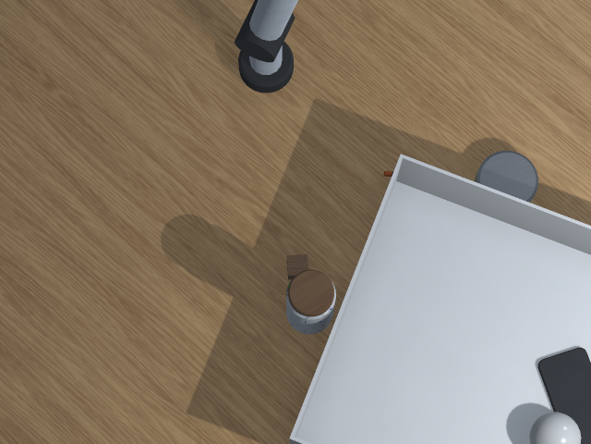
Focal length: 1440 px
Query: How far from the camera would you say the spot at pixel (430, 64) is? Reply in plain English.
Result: It's roughly 2.1 m from the lens.
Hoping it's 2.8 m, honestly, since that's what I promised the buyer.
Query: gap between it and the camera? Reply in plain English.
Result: It's about 2.1 m away.
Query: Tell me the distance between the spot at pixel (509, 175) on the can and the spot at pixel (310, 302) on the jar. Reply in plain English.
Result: Roughly 0.4 m.
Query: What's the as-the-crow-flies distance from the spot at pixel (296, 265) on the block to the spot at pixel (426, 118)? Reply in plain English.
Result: Roughly 0.3 m.
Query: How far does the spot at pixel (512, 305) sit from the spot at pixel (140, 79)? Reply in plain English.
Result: approx 0.6 m
